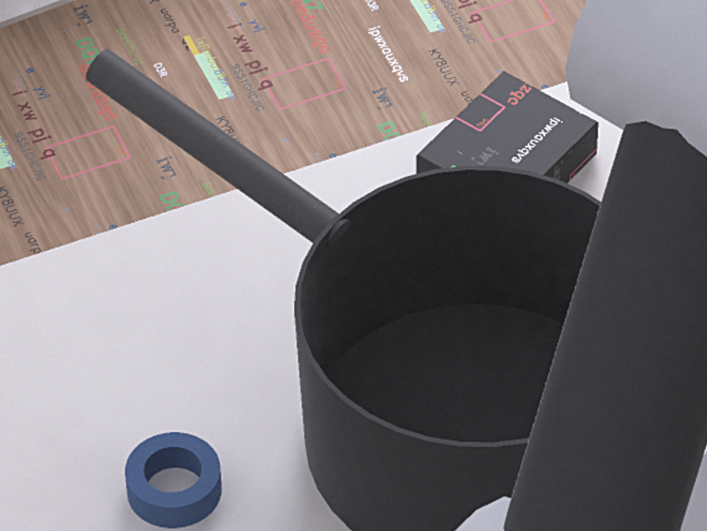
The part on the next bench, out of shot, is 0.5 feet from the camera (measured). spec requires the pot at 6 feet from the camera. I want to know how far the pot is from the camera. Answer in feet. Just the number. 6.8
